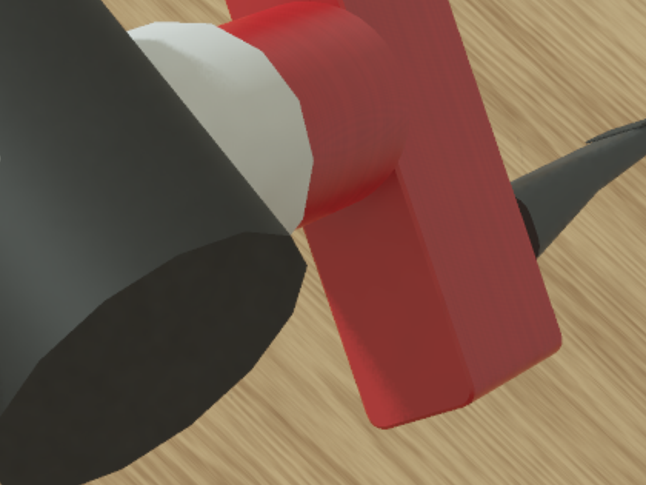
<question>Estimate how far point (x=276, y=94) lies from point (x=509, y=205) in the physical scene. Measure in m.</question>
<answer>~0.133 meters.</answer>
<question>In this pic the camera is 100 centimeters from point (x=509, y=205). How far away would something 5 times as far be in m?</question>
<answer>5 meters.</answer>
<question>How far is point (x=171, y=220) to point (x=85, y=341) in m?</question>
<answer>~0.027 meters.</answer>
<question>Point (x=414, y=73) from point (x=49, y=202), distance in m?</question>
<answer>~0.194 meters.</answer>
